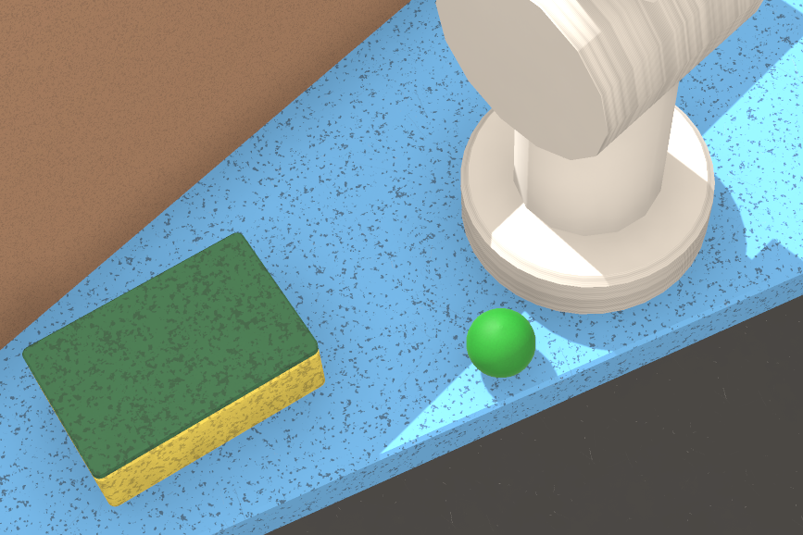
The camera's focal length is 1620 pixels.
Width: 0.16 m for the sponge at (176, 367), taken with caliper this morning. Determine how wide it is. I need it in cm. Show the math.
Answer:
True size = 16.0 cm (from the question)
There's nothing to calculate: the width is 16.0 cm.
